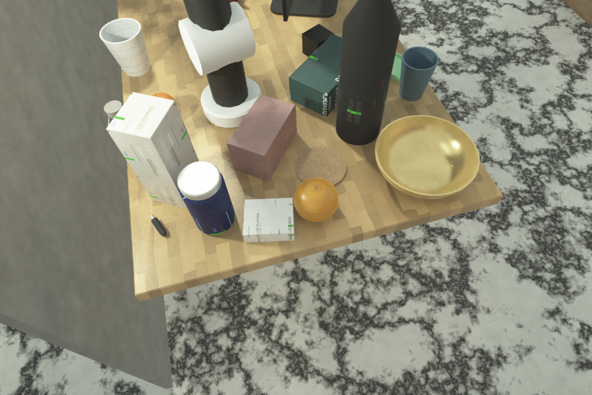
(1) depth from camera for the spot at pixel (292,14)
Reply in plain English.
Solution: The camera sees the spot at pixel (292,14) at a depth of 39.7 inches.
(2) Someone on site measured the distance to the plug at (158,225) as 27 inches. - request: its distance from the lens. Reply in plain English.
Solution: The distance between the lens and the plug at (158,225) is 27 inches.
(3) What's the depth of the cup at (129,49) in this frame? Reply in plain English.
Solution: The cup at (129,49) is at a depth of 33.1 inches.
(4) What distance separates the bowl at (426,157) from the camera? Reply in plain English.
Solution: The scene depth at the bowl at (426,157) is 29.6 inches.
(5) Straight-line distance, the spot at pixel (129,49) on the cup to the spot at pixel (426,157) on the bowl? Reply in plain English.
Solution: The segment joining the spot at pixel (129,49) on the cup and the spot at pixel (426,157) on the bowl has a length of 25.6 inches.
